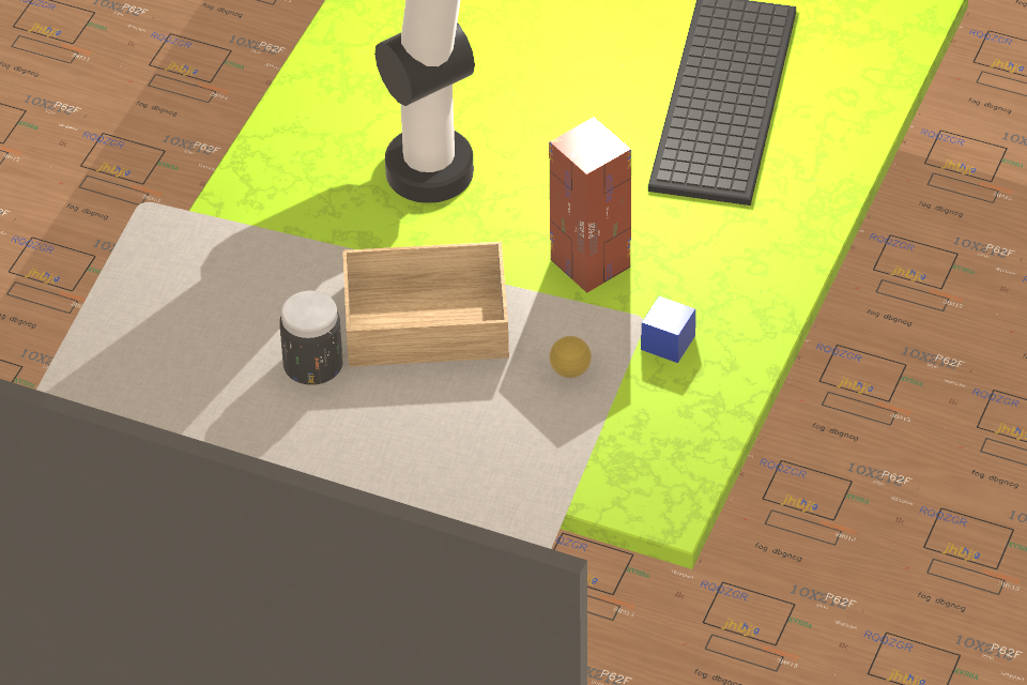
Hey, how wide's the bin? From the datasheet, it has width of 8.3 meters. It looks closer to 0.19 meters, so I'd double-check that 8.3 meters.
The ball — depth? 4.76 meters
